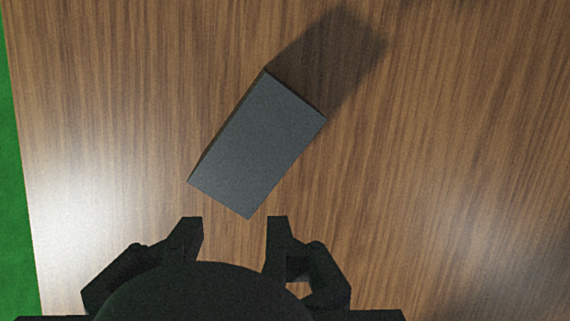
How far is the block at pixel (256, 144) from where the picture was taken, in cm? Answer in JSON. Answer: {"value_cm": 24.1}
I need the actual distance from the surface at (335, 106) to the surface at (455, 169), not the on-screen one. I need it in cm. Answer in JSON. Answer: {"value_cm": 14}
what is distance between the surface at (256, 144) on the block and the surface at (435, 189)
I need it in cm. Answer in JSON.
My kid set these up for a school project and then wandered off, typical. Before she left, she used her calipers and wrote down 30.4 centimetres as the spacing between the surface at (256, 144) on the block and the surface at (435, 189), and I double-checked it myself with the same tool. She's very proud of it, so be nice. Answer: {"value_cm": 30.4}
